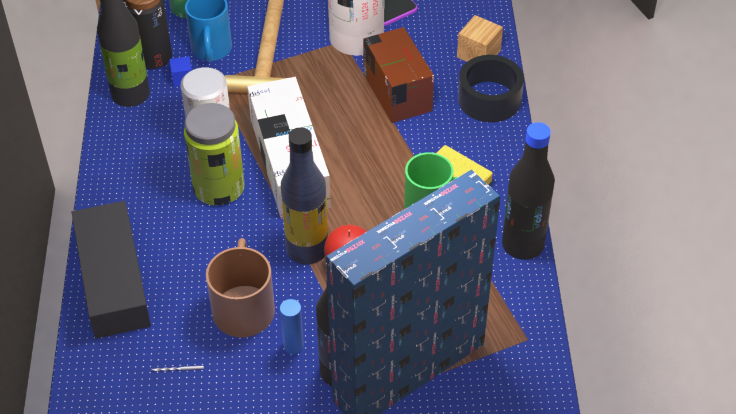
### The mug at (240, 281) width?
8 cm

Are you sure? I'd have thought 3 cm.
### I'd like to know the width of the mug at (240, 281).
8 cm

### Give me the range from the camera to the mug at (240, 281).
181 cm

